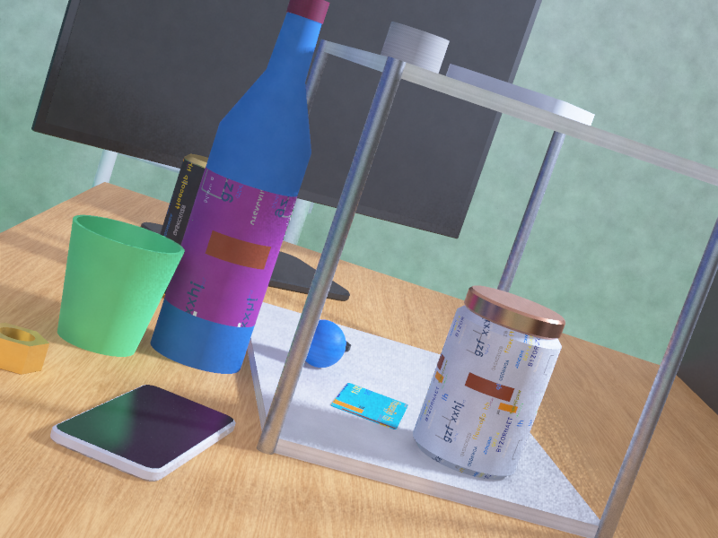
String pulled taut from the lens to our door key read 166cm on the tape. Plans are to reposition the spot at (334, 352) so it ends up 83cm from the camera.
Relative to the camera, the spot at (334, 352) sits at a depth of 103cm.
